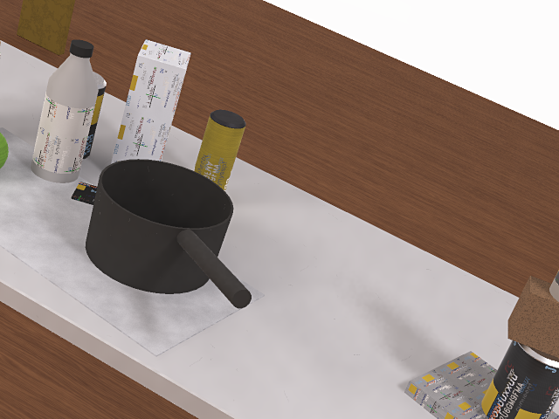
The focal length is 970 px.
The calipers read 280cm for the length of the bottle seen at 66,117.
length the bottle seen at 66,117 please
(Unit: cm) Roughly 19.9cm. The 280cm figure must have the wrong number or unit.
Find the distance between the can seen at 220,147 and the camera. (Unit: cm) 136.7cm
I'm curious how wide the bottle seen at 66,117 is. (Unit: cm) 6.5cm
